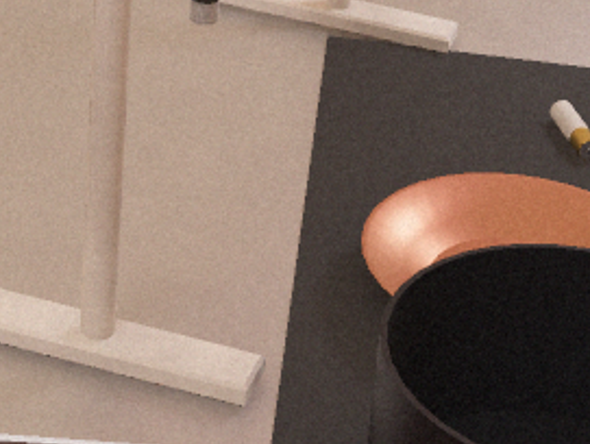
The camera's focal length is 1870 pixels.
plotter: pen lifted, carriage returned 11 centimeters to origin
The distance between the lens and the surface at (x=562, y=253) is 84.3 centimeters.
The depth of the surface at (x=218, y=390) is 87.7 centimeters.
